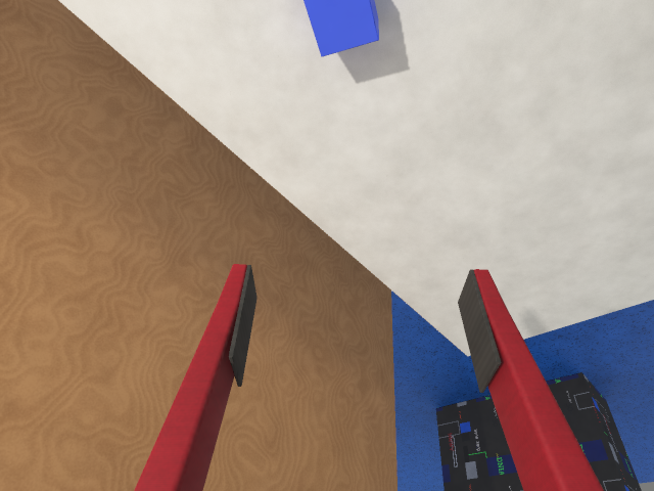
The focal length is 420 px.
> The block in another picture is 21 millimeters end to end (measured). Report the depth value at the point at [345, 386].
776 millimeters
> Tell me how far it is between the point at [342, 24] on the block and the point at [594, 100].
278 millimeters
